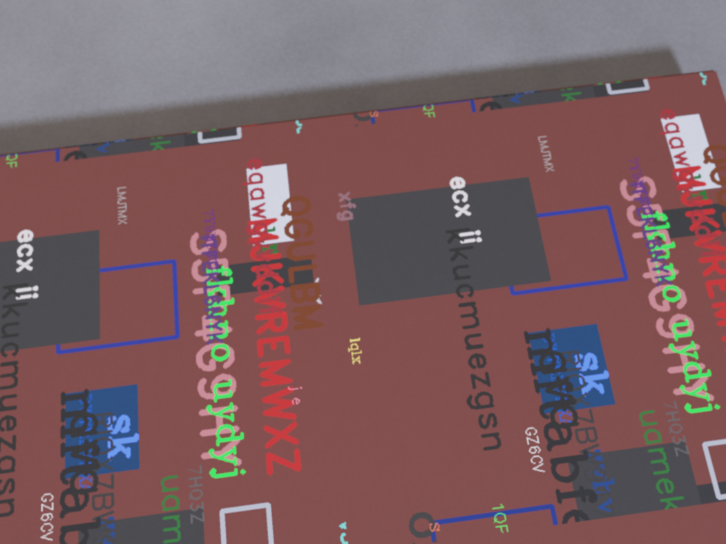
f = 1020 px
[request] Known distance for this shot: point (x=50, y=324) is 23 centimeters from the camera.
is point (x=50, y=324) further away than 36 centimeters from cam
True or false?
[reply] false
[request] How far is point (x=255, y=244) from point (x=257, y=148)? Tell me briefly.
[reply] Straight line: 2.6 centimeters.
